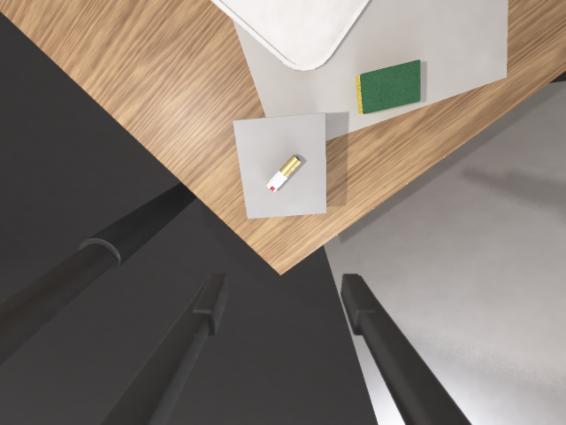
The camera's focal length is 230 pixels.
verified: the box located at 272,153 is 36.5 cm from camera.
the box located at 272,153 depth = 36.5 cm.
